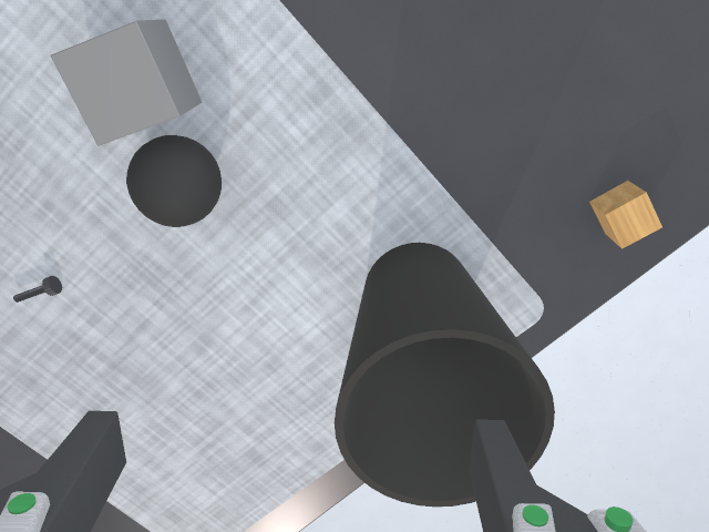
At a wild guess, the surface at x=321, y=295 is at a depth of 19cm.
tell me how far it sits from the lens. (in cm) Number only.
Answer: 30
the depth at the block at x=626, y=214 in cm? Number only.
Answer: 26
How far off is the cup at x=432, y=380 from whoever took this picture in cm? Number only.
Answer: 27.3
